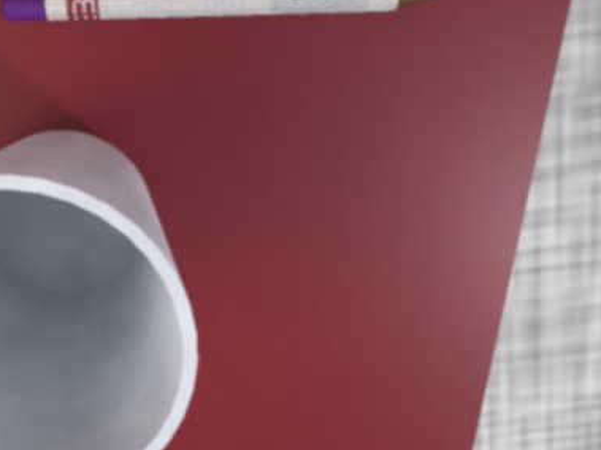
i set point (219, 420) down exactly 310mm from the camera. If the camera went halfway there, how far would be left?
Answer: 155mm
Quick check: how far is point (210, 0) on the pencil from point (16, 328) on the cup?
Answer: around 114mm
